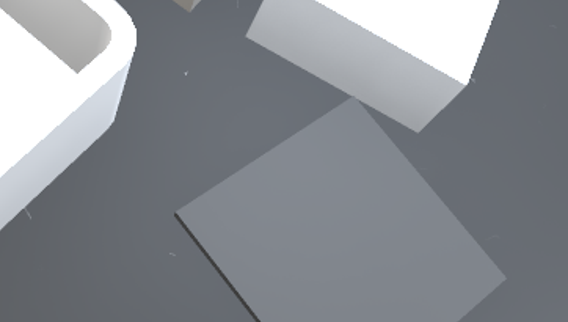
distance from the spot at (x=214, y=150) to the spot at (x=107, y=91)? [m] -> Estimated: 0.057m.
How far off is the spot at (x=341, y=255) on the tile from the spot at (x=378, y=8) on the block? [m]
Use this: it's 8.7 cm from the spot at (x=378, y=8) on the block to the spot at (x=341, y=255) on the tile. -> You said it's 0.087m.
